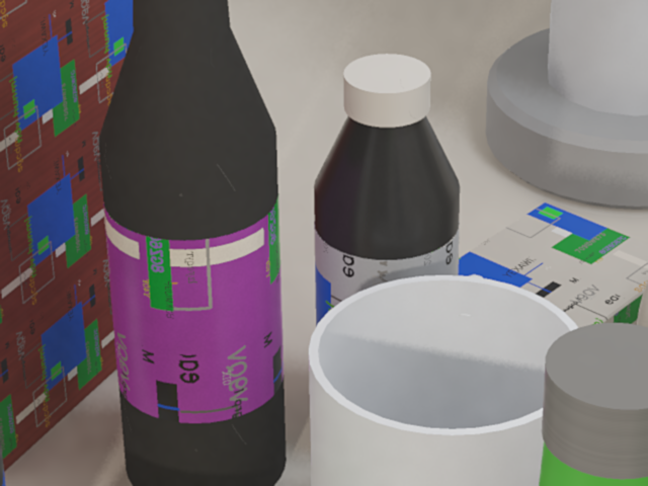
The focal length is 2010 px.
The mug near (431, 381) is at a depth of 70.7 cm.
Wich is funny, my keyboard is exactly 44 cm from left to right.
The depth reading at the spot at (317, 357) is 64.7 cm.
